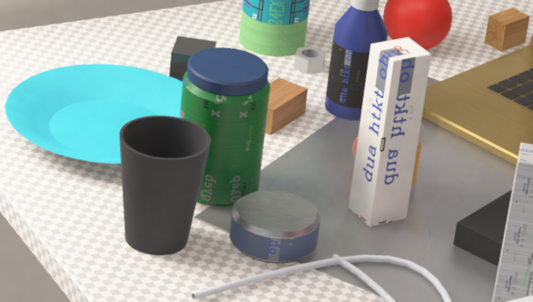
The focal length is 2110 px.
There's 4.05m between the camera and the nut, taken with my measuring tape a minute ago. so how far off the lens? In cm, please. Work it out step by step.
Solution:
Distance from the camera = 405.0 cm (from the question)
There's nothing to calculate: the depth is 405.0 cm.
